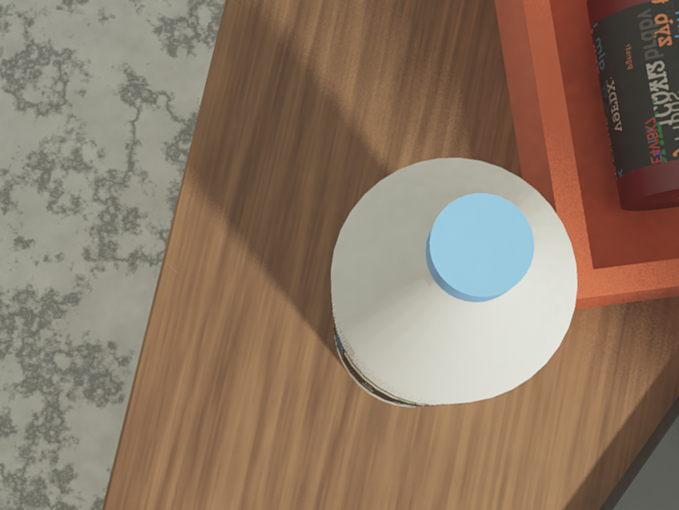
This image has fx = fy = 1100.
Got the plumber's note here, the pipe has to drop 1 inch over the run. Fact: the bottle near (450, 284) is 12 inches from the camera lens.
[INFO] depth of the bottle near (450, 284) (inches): 12
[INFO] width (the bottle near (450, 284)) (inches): 3
